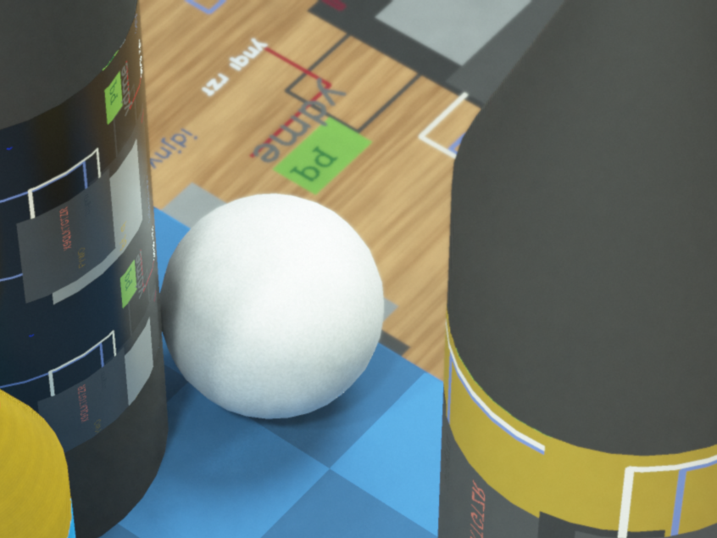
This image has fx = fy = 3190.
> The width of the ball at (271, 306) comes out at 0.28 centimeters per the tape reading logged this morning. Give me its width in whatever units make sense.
Roughly 5.5 centimeters. The 0.28 centimeters figure must have the wrong number or unit.
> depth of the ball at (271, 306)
77.9 centimeters.
